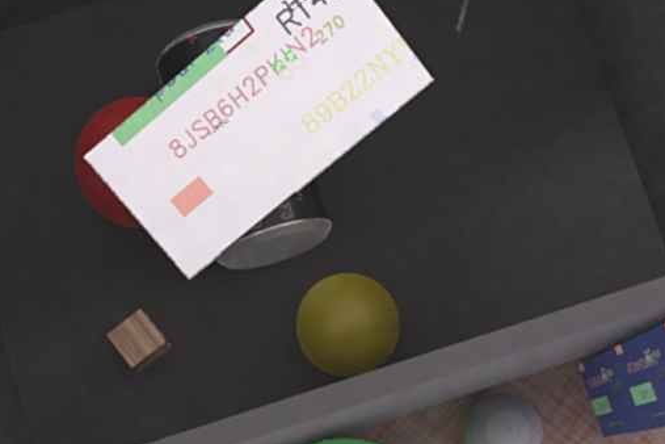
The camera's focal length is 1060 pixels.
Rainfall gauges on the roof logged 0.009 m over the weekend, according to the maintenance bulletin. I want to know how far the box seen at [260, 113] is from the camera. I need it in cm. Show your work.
Physical span ≈ 13.2 cm
Endpoints: (138, 220), (381, 11)
Span in the image = √((381 − 138)² + (220 − 11)²) = 321 px
Depth = focal length × physical span / span in the image = 1060 × 13.2 / 321 = 43.6 cm
